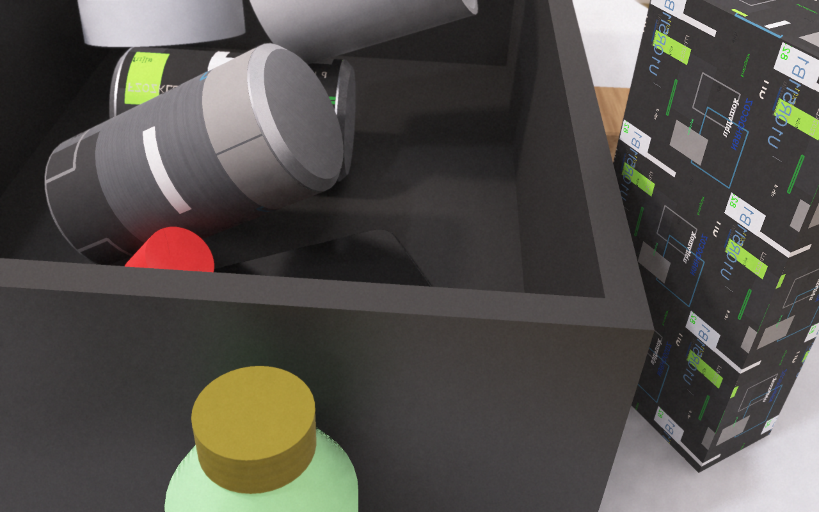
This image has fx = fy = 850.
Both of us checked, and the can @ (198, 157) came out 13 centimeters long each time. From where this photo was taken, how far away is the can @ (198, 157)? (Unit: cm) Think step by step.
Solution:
Physical size = 13.0 cm (from the question)
Edge pixels: (60, 229), (330, 100)
Apparent size = sqrt((330 - 60)**2 + (229 - 100)**2) = 299 px
Distance = focal length * physical size / apparent size = 850 * 13.0 / 299 = 37.0 cm
